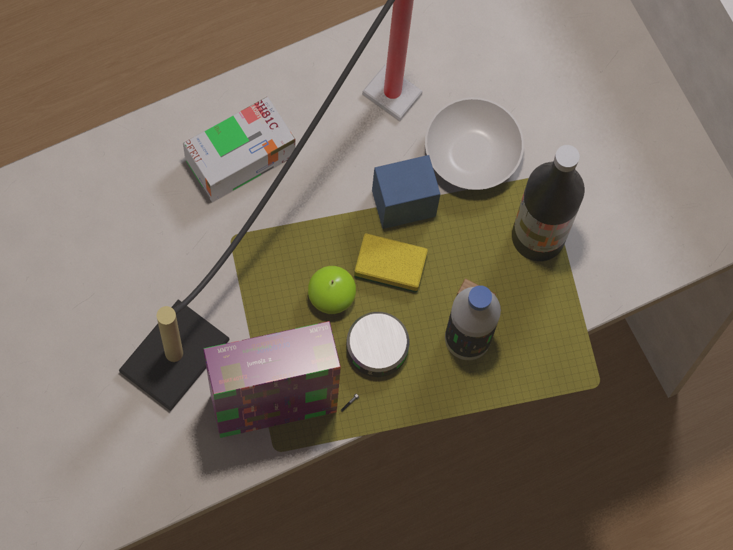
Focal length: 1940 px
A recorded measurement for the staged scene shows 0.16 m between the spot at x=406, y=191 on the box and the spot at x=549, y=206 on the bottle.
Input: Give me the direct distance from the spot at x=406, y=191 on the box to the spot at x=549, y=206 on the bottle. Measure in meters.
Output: 0.16 m.
